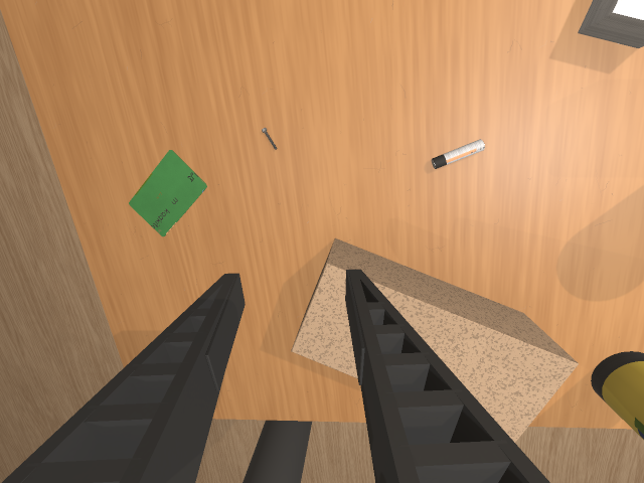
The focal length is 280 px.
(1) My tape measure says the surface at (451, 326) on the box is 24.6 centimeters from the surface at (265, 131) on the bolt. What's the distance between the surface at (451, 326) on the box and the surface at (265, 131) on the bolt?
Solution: 24.6 centimeters
